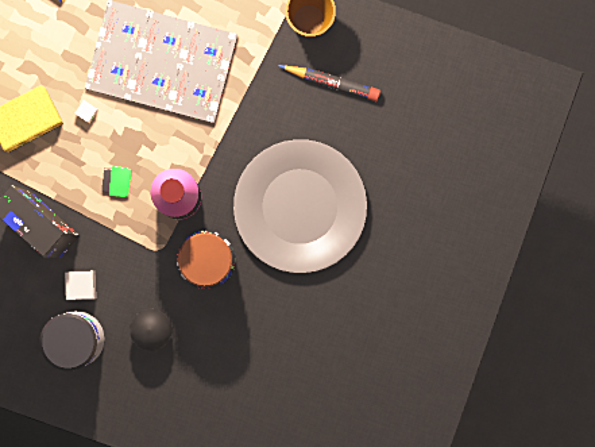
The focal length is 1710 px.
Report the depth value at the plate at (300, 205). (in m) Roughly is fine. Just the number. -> 2.3
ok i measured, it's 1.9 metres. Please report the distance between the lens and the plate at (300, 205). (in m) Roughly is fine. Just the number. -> 1.9
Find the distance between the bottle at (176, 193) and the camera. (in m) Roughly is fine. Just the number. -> 1.8
